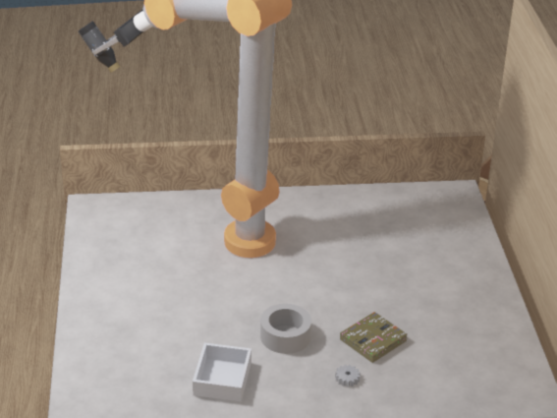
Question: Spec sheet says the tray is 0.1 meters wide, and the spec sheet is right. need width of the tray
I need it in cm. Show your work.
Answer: Actual size = 10.0 cm (from the question)
Answer: 10.0 cm
